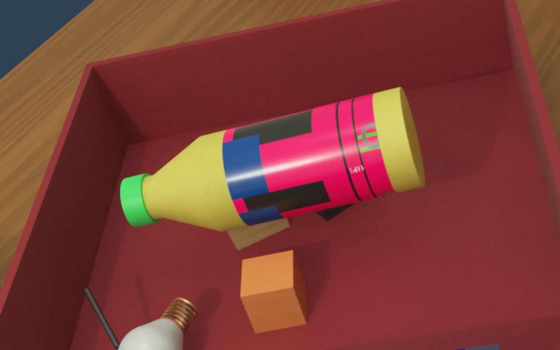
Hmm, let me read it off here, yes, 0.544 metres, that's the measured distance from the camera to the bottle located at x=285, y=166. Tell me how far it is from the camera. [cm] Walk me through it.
Distance from the camera = 54.4 cm (from the question)
No estimate is needed, so the answer is 54.4 cm.
